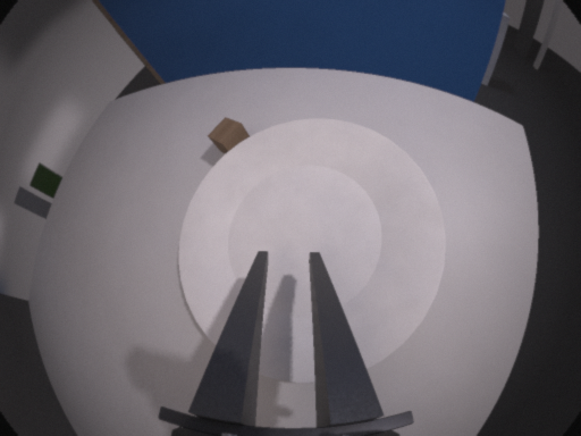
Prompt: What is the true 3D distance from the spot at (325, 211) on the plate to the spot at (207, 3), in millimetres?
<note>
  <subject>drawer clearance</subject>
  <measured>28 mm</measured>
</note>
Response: About 699 mm.

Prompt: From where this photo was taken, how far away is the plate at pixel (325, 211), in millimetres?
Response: About 184 mm.

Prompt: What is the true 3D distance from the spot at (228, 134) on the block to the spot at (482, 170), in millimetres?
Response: About 272 mm.

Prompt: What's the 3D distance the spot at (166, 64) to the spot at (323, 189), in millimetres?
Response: About 999 mm.

